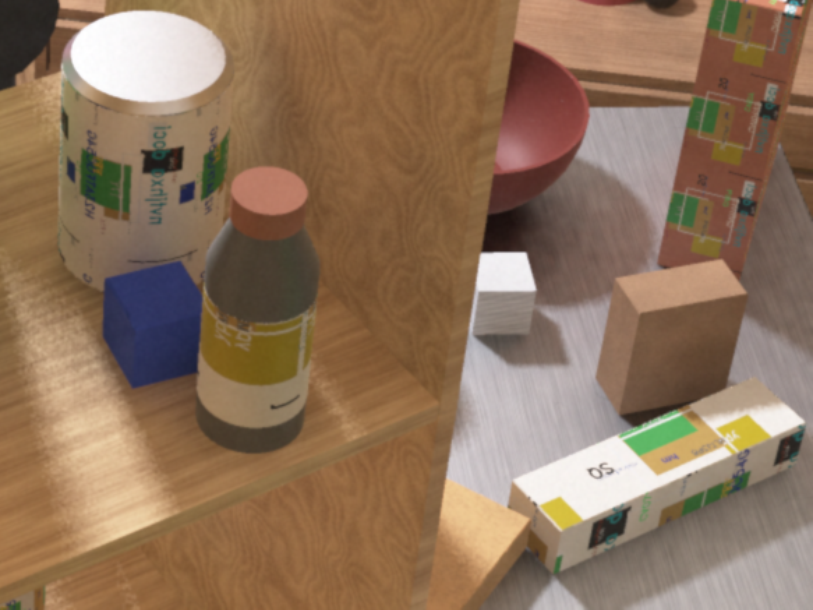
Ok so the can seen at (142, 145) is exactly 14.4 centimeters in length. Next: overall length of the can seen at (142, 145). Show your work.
True size ≈ 14.4 cm (given)
So the length is 14.4 cm.
